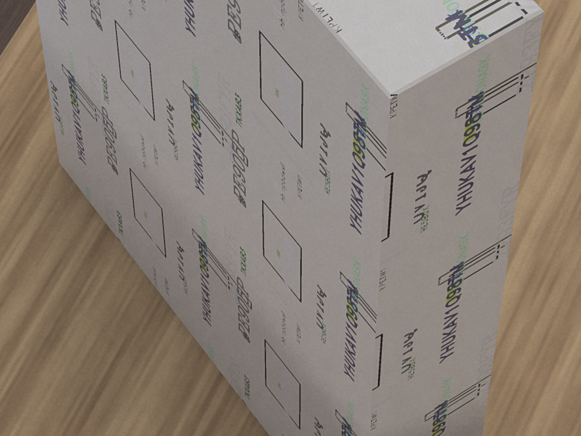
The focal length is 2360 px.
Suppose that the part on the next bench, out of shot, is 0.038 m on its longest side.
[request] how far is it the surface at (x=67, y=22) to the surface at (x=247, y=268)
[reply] 0.113 m
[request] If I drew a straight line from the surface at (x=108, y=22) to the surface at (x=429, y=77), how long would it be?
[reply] 0.199 m
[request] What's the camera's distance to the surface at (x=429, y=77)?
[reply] 0.612 m
